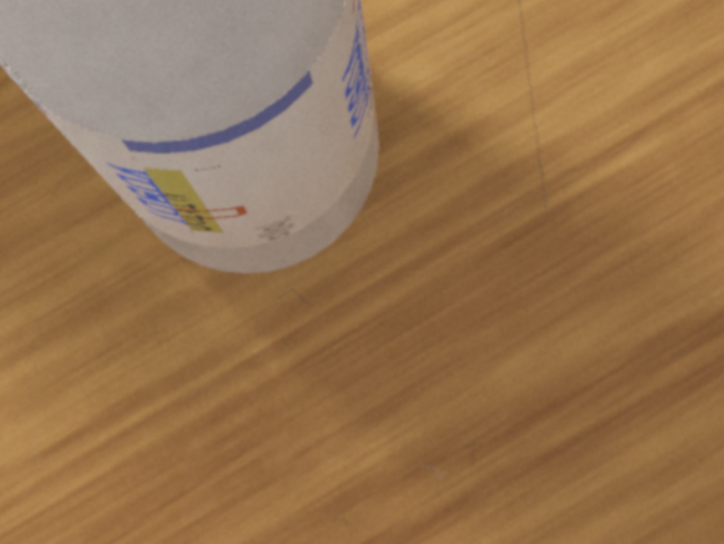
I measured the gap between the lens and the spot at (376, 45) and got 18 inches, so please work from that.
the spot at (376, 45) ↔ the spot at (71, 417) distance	6 inches
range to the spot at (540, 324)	17 inches
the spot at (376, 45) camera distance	18 inches
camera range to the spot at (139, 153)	12 inches
